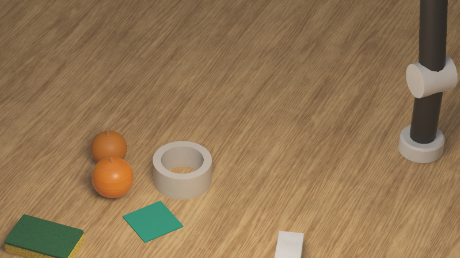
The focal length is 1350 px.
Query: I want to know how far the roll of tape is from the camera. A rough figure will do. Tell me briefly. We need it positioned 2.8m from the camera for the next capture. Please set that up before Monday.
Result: The camera is separated from the roll of tape by 2.4m.
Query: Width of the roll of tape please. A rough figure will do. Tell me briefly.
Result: The width of the roll of tape is 0.1m.
